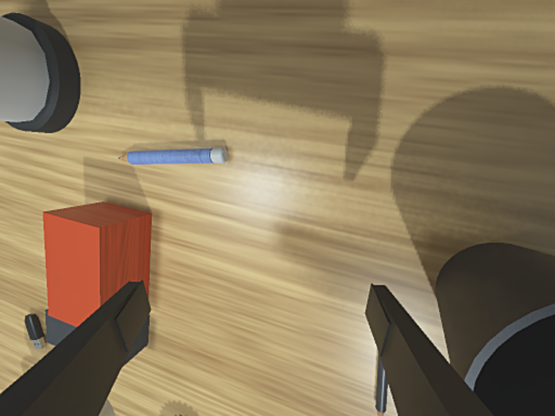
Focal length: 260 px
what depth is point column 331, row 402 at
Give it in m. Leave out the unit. 0.206
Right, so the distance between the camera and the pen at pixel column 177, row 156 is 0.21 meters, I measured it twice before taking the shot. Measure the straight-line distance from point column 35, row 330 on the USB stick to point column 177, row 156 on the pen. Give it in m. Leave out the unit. 0.294
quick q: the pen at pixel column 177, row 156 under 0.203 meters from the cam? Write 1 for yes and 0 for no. 0
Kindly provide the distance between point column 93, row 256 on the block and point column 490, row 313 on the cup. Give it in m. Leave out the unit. 0.24
